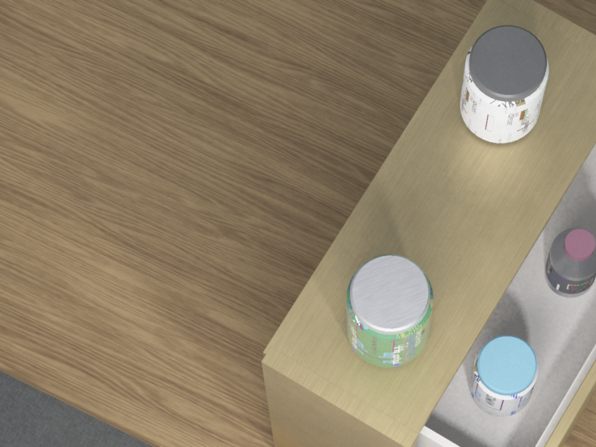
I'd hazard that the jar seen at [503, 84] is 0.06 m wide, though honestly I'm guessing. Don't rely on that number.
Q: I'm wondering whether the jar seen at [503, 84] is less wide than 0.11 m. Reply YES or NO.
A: YES
